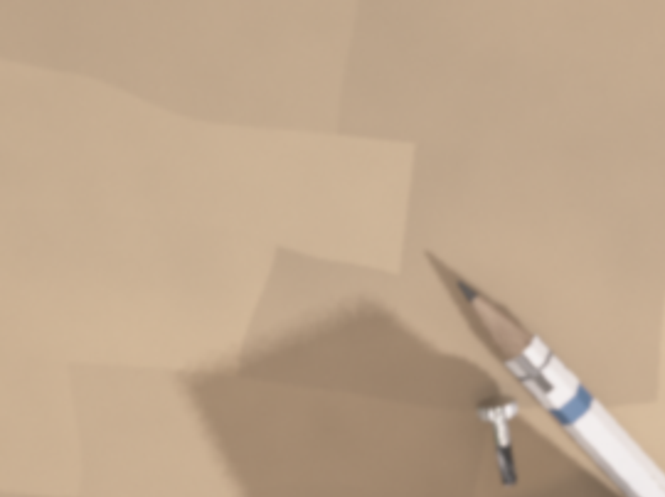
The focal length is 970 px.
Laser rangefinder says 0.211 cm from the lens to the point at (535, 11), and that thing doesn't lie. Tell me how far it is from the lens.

It looks closer to 0.211 metres, so I'd double-check that 0.211 cm.

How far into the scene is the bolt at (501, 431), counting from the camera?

0.219 metres.

